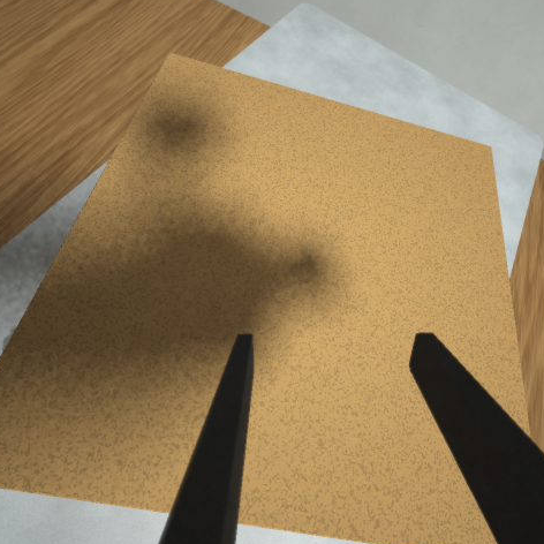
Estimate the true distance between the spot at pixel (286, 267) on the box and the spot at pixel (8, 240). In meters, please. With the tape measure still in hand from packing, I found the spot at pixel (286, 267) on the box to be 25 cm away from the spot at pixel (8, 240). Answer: 0.25 m
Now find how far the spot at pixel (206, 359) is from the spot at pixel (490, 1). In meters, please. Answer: 0.736 m
